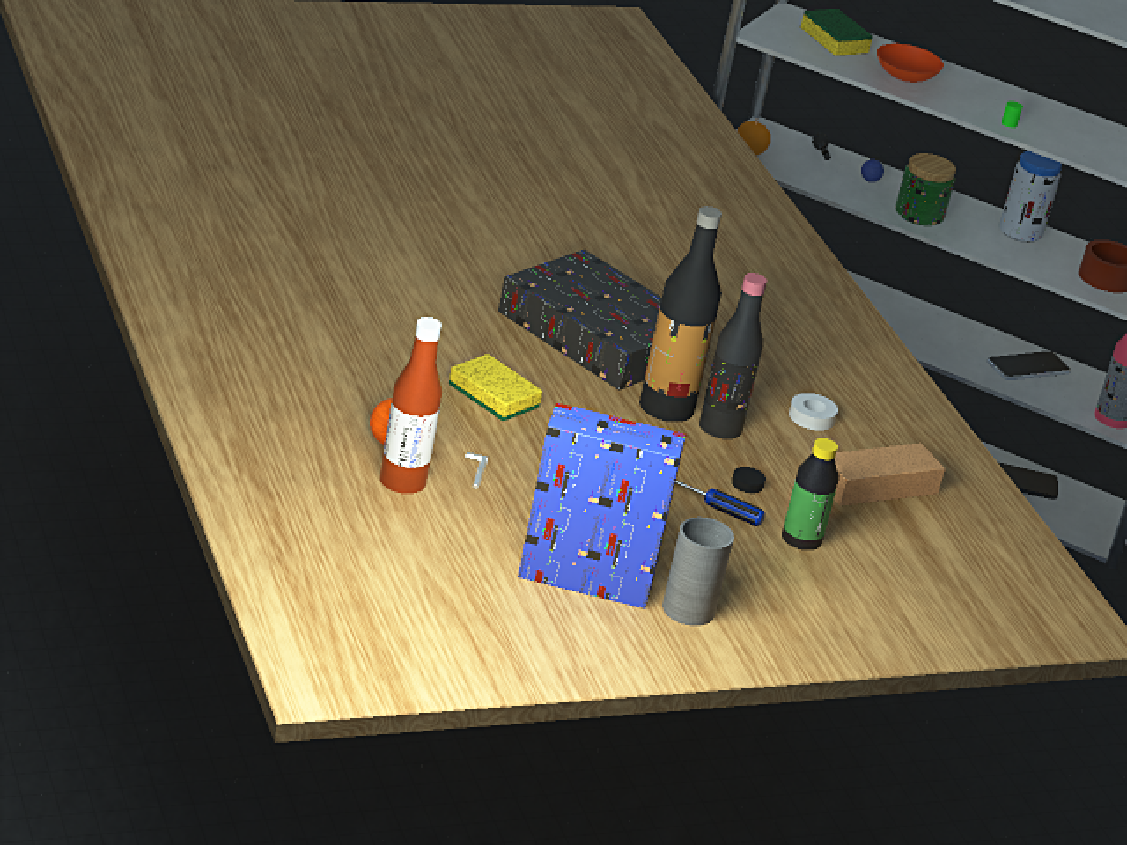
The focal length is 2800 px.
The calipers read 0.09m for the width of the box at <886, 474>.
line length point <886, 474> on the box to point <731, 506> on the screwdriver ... 0.29m
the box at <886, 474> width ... 0.09m
